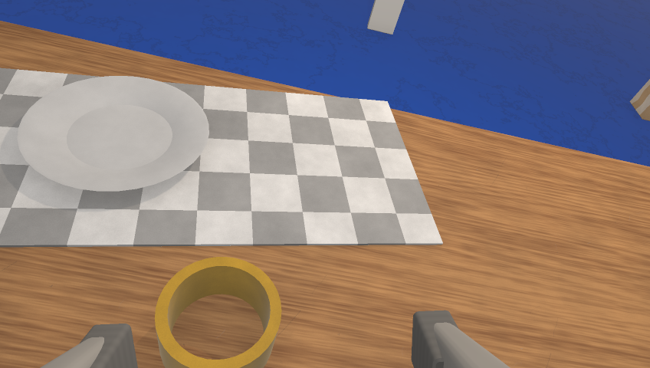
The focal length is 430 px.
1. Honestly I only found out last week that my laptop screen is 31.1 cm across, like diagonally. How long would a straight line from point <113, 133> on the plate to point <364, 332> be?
34.5 cm.
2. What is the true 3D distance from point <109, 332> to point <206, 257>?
31.9 cm.
